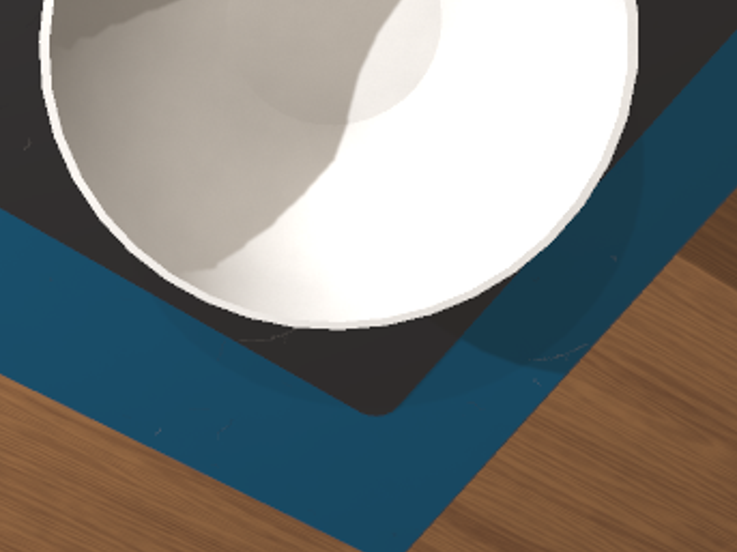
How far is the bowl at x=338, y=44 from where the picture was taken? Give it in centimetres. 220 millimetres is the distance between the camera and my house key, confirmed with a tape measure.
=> 40
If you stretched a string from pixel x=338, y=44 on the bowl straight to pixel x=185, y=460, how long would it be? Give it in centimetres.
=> 19.8
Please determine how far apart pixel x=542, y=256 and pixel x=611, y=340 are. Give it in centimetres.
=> 99.7
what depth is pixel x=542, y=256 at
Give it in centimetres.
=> 44.9
